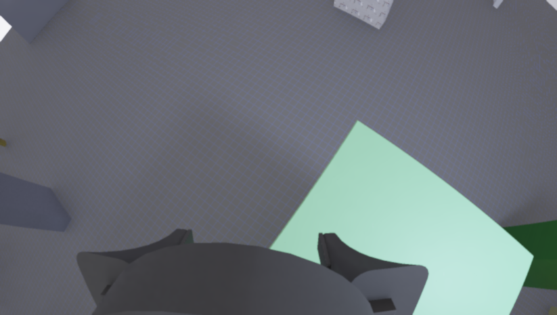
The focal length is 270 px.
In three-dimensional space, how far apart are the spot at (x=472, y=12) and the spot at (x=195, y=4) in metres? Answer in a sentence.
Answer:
The 3D distance between the spot at (x=472, y=12) and the spot at (x=195, y=4) comes to 2.396 metres.
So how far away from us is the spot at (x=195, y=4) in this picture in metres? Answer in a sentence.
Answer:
The spot at (x=195, y=4) sits 1.759 metres from the camera.
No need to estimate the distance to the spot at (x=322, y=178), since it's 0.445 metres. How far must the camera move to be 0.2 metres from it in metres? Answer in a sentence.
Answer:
It works out to 0.245 metres.
